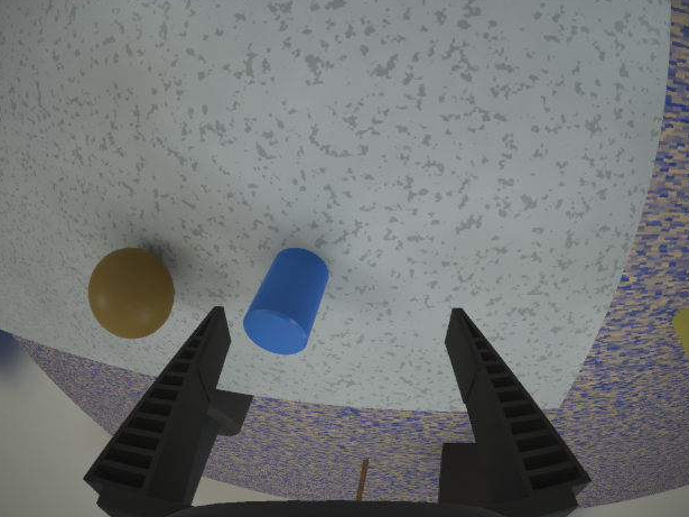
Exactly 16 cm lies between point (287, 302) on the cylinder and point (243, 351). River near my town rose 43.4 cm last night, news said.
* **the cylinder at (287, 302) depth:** 20 cm
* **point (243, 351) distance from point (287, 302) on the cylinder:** 16 cm
